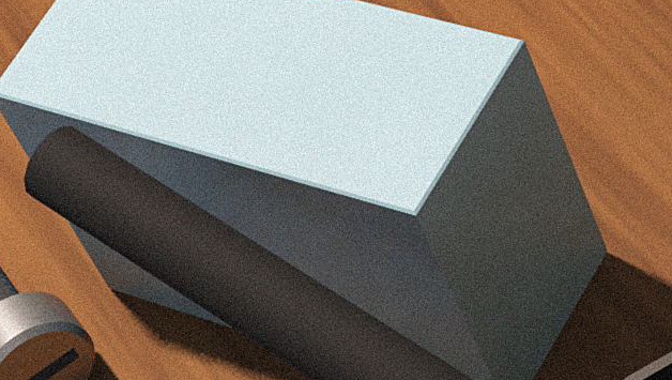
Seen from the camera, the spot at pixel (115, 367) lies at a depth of 90.5cm.
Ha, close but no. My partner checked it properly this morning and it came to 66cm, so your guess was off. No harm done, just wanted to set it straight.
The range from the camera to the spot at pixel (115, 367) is 66cm.
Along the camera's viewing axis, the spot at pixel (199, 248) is 56cm out.
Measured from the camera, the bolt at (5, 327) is 63.9cm away.
